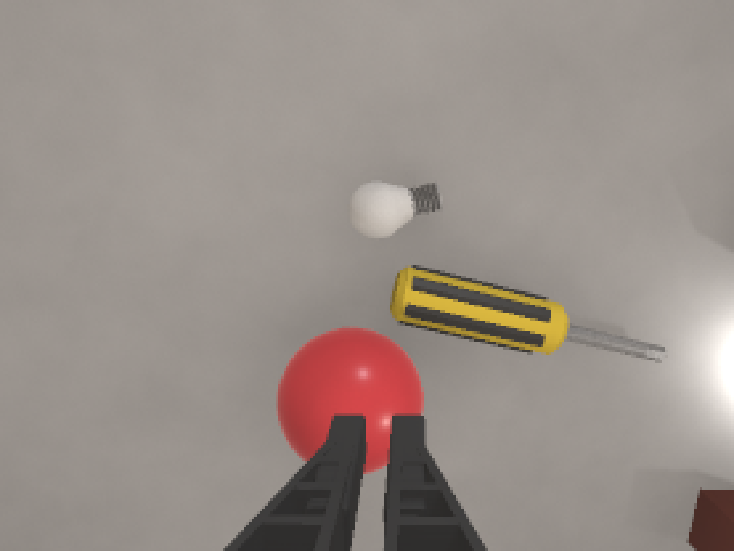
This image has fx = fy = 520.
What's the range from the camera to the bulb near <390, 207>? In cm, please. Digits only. 20.4
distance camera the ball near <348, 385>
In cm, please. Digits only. 18.4
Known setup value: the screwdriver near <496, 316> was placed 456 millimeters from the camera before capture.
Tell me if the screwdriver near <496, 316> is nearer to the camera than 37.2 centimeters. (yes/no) No
